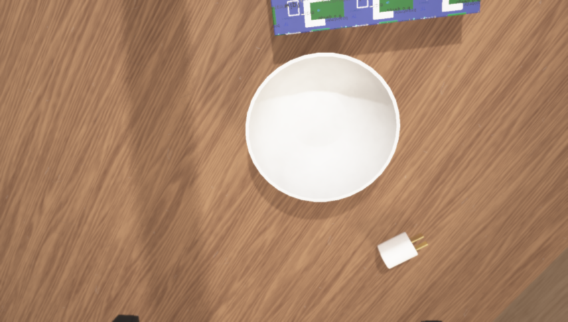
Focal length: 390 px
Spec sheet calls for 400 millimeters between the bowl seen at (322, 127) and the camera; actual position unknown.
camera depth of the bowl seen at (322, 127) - 444 millimeters
